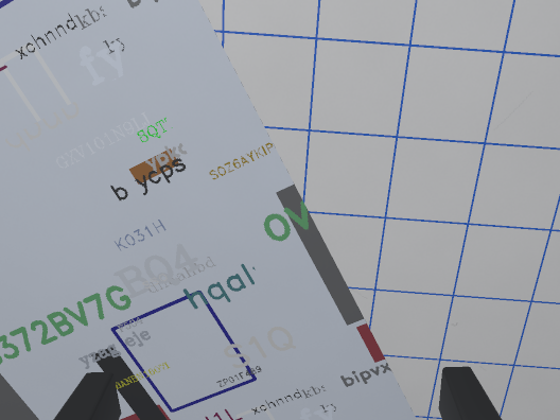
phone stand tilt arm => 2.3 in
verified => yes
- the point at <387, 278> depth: 7.2 in.
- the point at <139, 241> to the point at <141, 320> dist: 1.3 in.
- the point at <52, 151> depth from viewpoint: 6.7 in.
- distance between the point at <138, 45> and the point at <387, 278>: 4.5 in.
